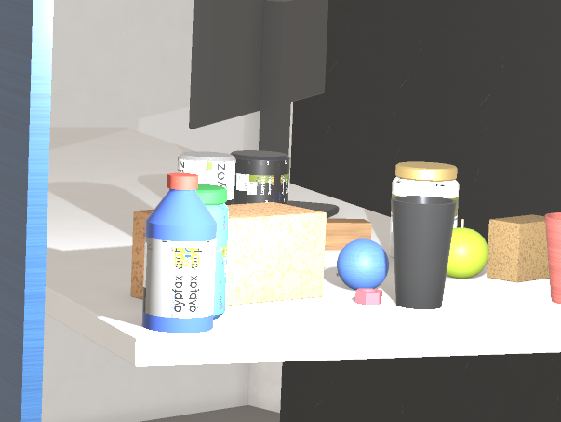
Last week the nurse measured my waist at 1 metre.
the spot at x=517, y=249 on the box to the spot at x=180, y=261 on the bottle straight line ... 0.55 metres
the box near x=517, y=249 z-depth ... 3.07 metres
